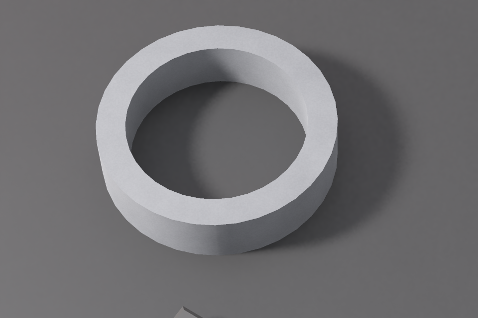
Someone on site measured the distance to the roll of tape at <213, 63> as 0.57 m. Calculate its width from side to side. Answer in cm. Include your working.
Distance from the camera = 57.0 cm (given)
Edges: (98, 151), (337, 129)
Size in the image = sqrt((337 - 98)**2 + (151 - 129)**2) = 240 px
Focal length ~ 1810 px
Real size = distance from the camera * size in the image / focal length = 57.0 * 240 / 1810 = 7.6 cm
